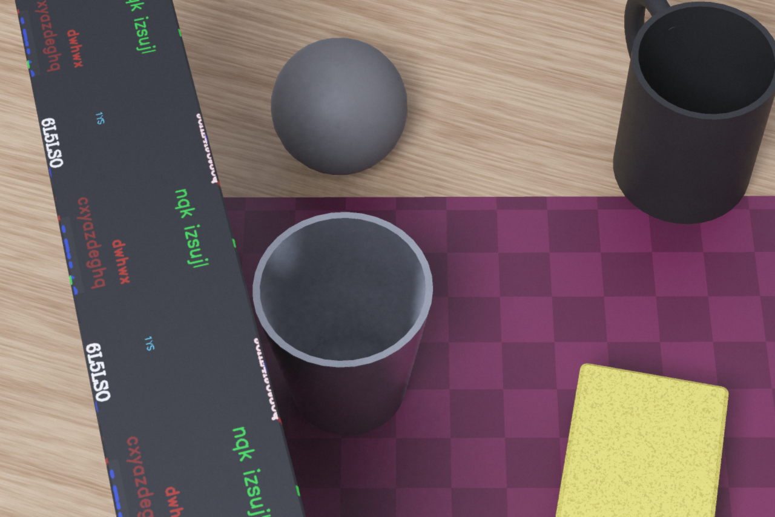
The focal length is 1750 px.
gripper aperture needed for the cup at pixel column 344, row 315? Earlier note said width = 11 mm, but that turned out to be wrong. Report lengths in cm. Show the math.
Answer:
Distance: about 73.3 cm
Opposite edges: (274, 353), (432, 284)
Apparent span = sqrt((432 - 274)^2 + (353 - 284)^2) = 172 px
Physical span = distance * apparent span / focal length = 73.3 * 172 / 1750 = 7.2 cm
